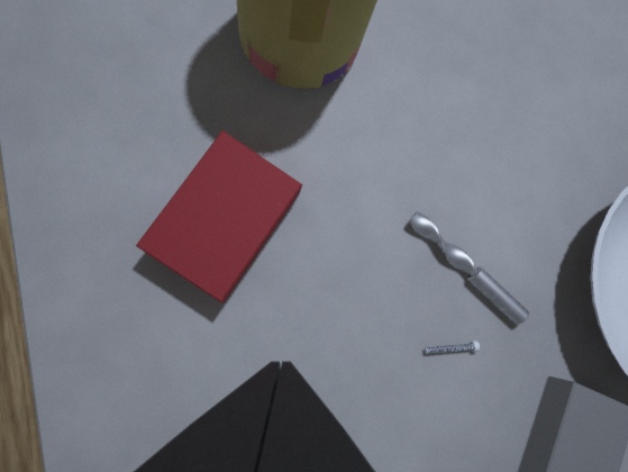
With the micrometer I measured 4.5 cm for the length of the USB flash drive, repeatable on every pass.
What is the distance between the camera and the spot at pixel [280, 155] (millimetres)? 274 millimeters.
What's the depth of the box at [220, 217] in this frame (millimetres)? I'd say 241 millimeters.
